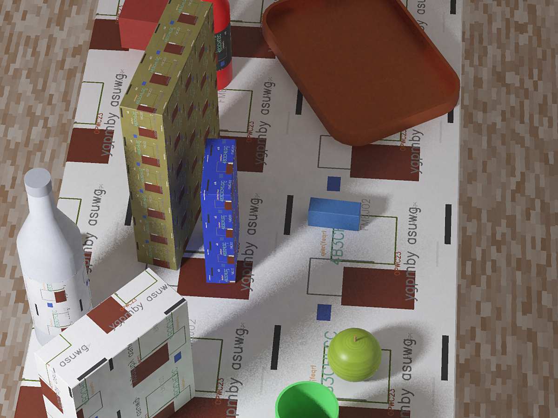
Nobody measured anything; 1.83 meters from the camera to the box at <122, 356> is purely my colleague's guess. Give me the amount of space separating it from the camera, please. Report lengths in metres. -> 1.91 meters.
